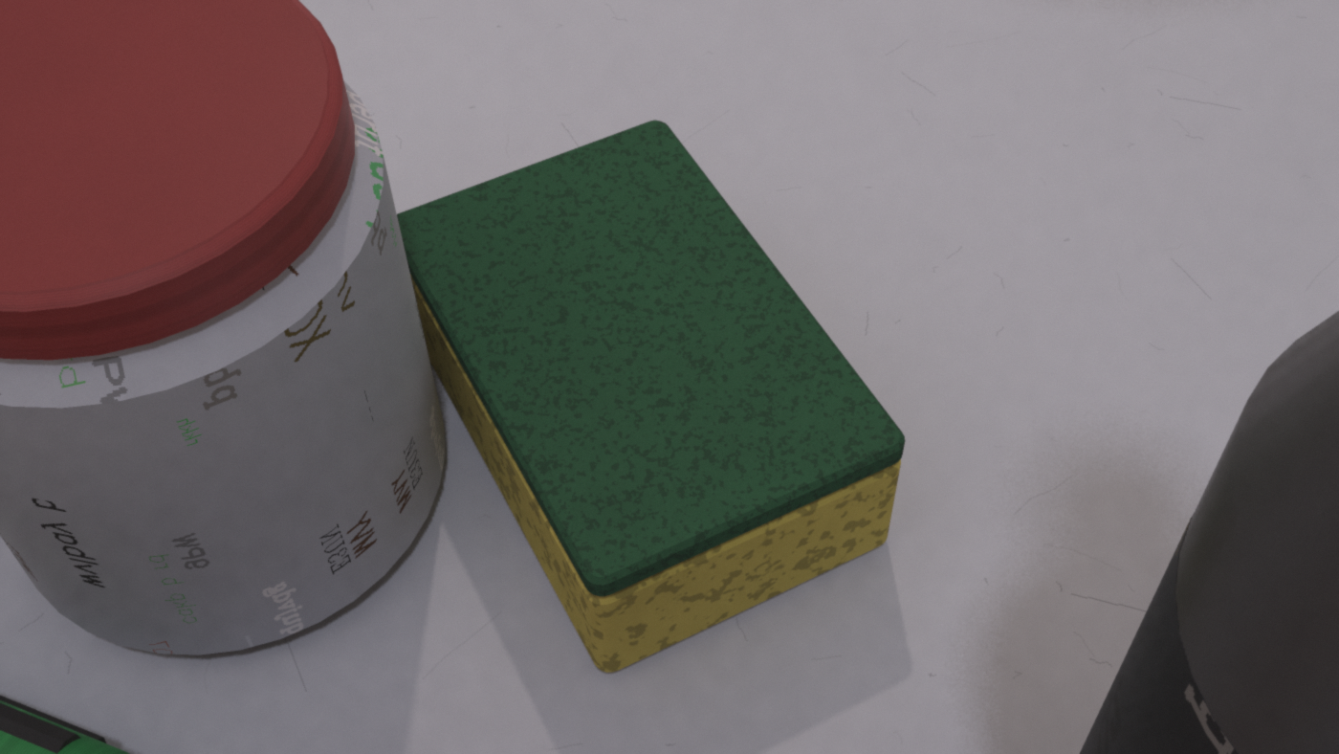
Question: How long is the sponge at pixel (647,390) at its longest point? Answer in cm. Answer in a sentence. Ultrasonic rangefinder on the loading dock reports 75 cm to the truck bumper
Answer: My estimate is 10.6 cm.

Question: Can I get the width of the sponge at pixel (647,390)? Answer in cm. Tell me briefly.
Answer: Somewhere near 7.1 cm.

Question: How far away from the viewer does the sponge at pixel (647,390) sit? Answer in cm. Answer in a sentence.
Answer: It's 28.9 cm away.

